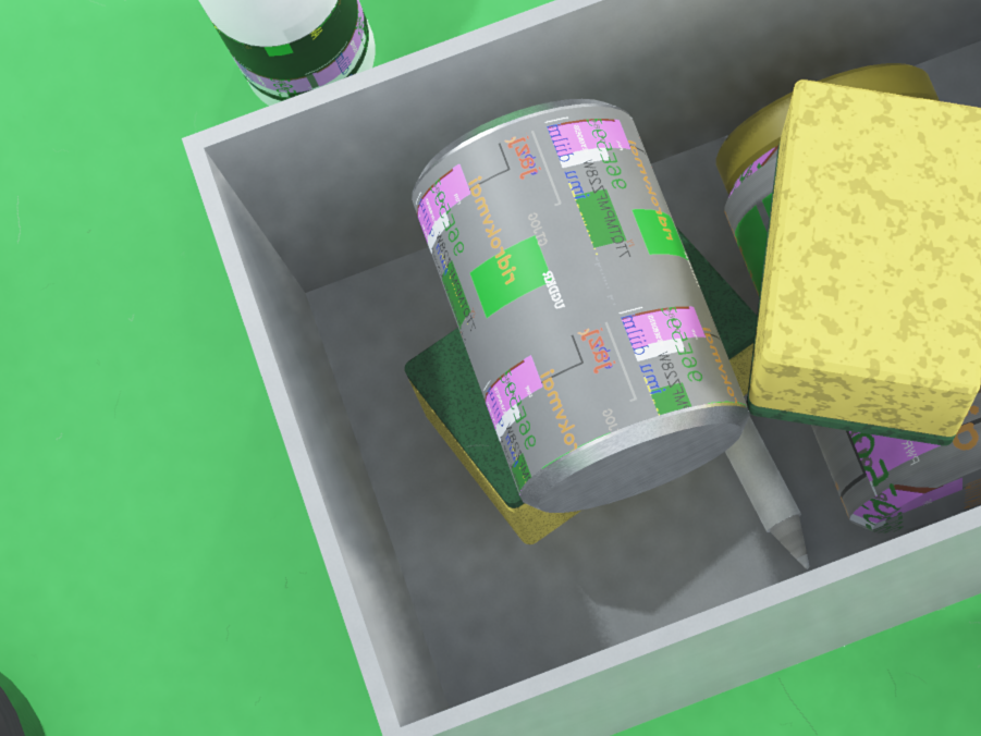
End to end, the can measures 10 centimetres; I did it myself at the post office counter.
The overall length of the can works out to 10 centimetres.
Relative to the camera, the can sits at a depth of 56 centimetres.
